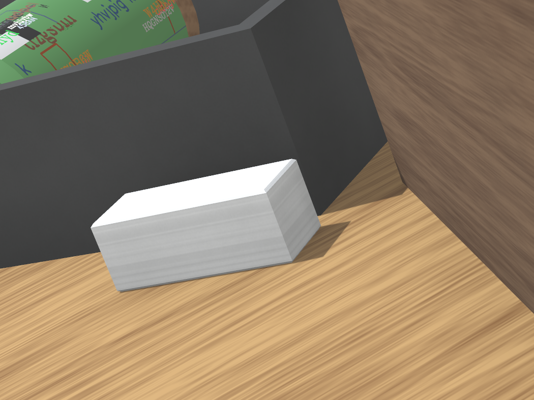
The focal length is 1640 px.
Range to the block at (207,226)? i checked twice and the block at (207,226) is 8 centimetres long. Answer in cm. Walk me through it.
True size = 8.0 cm (from the question)
Opposite edges: (100, 250), (313, 206)
Size in pixels = √((313 − 100)² + (250 − 206)²) = 217 px
Distance = focal length × true size / size in pixels = 1640 × 8.0 / 217 = 60.5 cm
